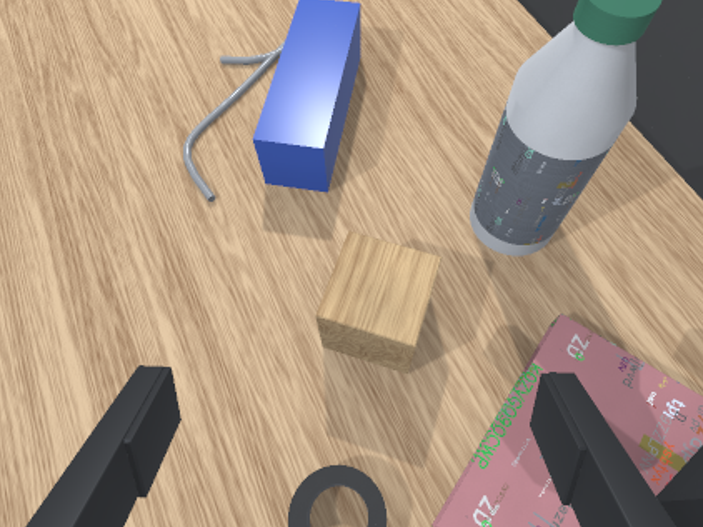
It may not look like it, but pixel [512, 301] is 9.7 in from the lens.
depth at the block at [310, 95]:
10.3 in
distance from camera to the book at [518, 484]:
7.7 in
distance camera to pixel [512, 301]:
9.7 in
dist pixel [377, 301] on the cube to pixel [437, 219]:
3.3 in
